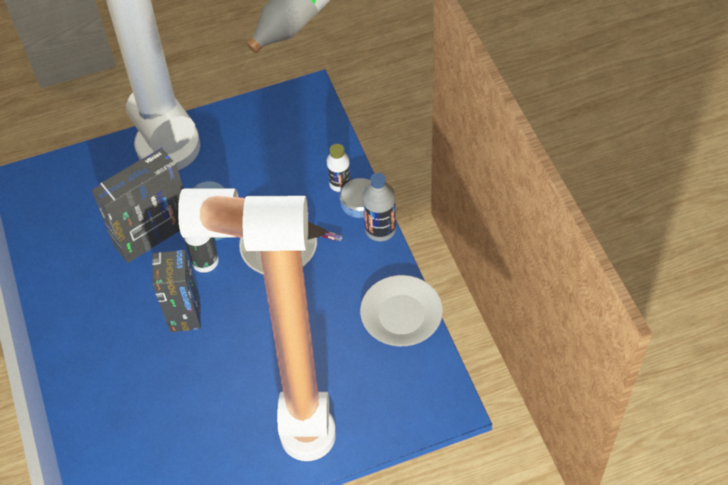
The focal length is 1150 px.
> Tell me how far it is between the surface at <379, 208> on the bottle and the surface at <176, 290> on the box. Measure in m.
Approx. 0.43 metres
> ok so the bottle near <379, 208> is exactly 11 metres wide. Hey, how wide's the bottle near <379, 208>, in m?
Roughly 0.06 metres. The 11 metres figure must have the wrong number or unit.
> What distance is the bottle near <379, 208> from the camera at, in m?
Approx. 2.28 metres
